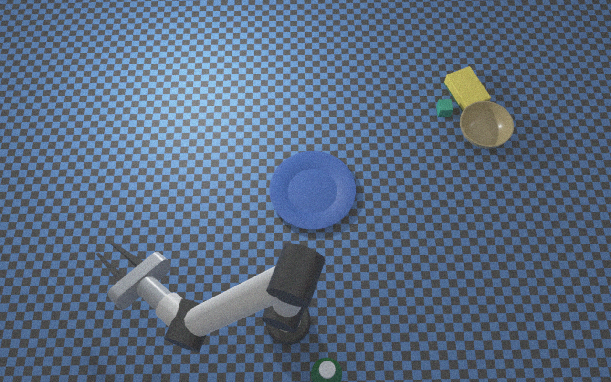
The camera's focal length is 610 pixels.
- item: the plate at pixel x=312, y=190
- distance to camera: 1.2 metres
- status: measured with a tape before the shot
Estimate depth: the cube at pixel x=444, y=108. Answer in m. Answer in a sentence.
Along the camera's viewing axis, the cube at pixel x=444, y=108 is 1.25 meters out.
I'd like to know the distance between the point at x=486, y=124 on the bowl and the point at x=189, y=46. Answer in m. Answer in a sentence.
The Euclidean distance from the point at x=486, y=124 on the bowl to the point at x=189, y=46 measures 0.666 meters.
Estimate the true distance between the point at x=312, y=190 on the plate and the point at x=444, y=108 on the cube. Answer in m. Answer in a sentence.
The straight-line distance between the point at x=312, y=190 on the plate and the point at x=444, y=108 on the cube is 0.324 meters.
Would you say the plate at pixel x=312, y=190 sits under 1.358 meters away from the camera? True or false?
True
